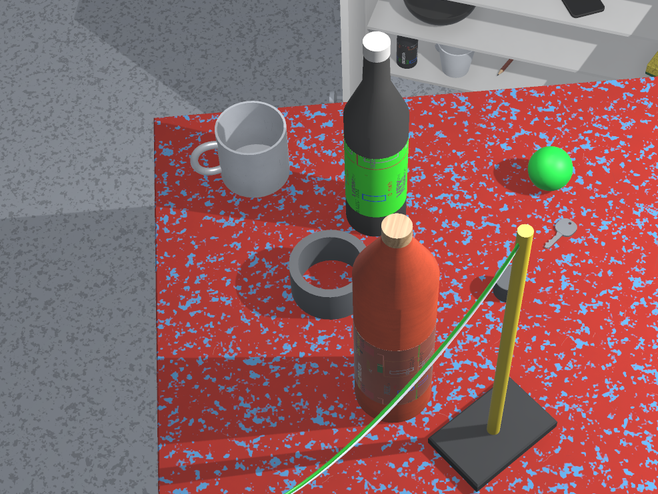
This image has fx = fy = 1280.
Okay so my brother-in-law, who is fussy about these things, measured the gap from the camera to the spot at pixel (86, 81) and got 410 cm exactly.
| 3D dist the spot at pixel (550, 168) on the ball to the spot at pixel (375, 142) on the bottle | 36 cm |
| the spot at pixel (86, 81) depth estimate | 410 cm |
